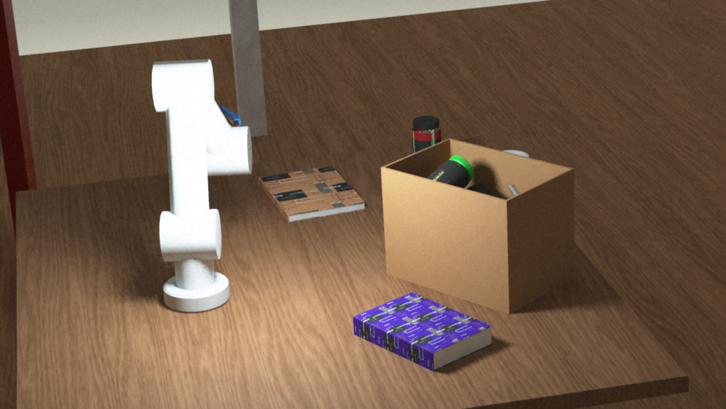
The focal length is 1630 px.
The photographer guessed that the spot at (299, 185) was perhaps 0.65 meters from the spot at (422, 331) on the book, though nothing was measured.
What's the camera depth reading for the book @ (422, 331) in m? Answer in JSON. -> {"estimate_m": 2.82}
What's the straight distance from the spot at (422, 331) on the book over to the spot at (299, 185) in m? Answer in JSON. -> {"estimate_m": 0.83}
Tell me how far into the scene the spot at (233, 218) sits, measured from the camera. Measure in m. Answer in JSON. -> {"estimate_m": 3.45}
